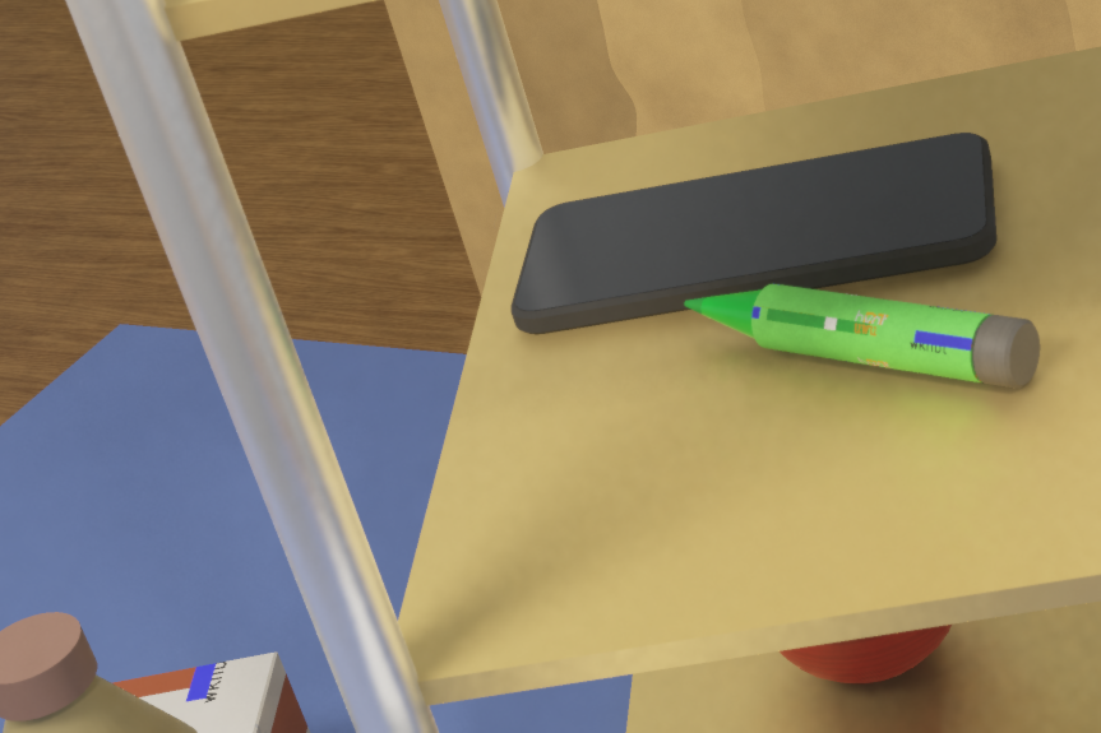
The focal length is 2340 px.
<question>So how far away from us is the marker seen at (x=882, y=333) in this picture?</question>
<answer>About 24.6 inches from the camera.</answer>
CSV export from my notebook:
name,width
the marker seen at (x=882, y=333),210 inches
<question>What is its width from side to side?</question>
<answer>210 inches can't be right. It looks like about 0.7 inches.</answer>
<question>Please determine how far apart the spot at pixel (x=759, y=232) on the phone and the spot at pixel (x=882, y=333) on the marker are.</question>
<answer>Roughly 3.5 inches in a straight line.</answer>
